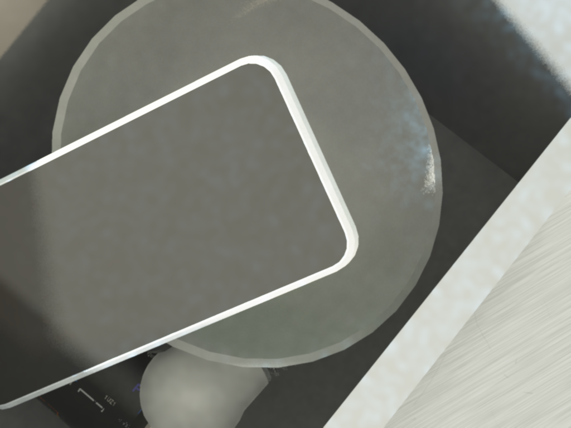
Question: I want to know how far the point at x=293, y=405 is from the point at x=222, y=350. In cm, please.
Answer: 15.9

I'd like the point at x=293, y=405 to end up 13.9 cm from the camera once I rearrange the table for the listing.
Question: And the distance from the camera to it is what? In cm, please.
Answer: 56.3

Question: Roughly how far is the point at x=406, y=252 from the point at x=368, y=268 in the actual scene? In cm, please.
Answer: 1.6

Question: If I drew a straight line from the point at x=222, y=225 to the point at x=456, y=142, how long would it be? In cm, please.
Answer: 24.9

